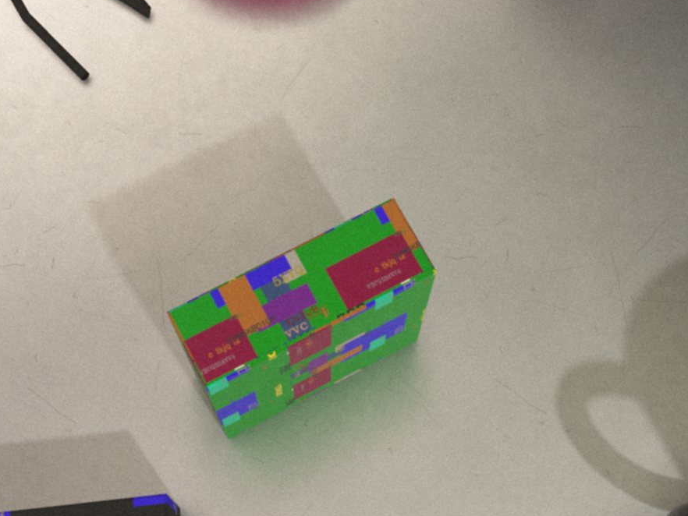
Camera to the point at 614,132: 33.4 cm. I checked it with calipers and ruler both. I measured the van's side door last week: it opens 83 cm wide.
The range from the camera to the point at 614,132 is 33.4 cm.
